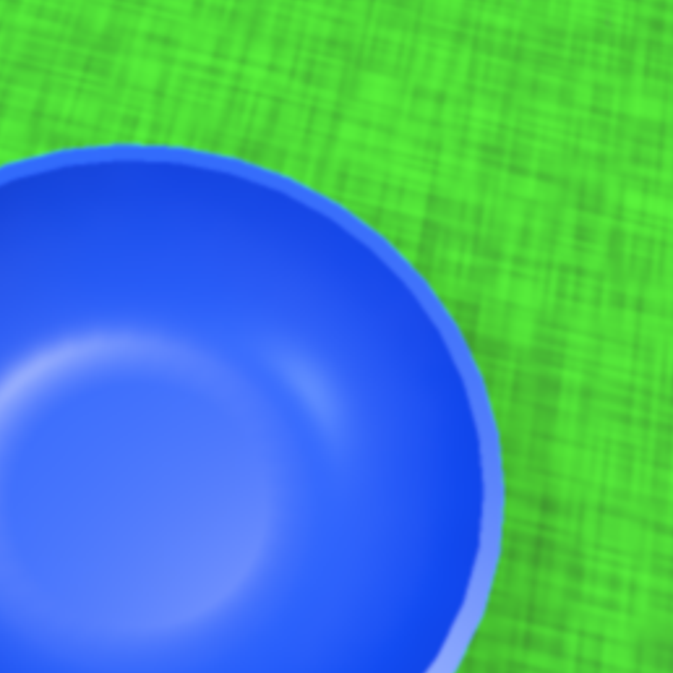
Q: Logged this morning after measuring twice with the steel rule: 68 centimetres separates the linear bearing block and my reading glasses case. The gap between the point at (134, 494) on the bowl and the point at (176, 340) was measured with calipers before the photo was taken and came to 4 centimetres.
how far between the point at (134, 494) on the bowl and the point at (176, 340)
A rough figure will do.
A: 4 centimetres.
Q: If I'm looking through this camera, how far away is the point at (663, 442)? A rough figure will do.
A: 29 centimetres.
